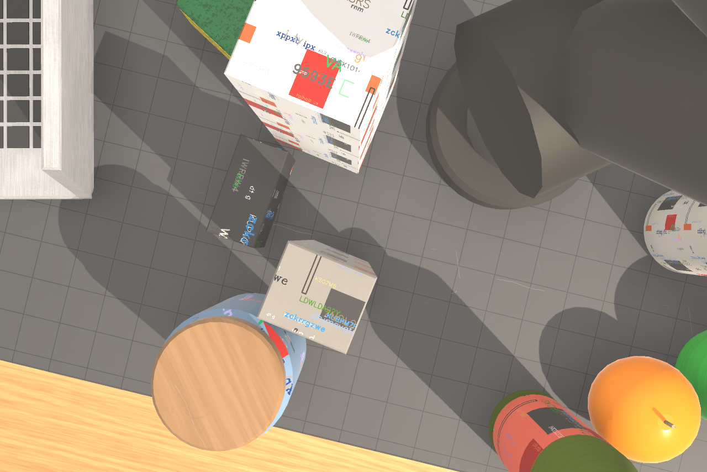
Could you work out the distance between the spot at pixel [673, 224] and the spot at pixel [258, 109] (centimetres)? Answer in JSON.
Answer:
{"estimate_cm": 28.5}
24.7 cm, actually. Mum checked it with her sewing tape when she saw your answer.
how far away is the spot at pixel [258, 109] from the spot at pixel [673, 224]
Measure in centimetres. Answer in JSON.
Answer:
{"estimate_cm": 24.7}
